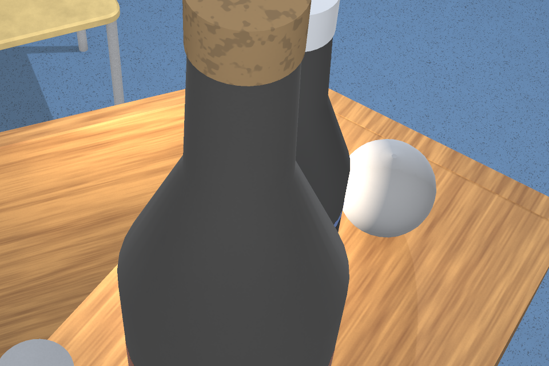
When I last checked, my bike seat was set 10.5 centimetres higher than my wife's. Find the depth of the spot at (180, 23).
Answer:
I'd say 297.7 centimetres.
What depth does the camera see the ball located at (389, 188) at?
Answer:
Approximately 50.1 centimetres.
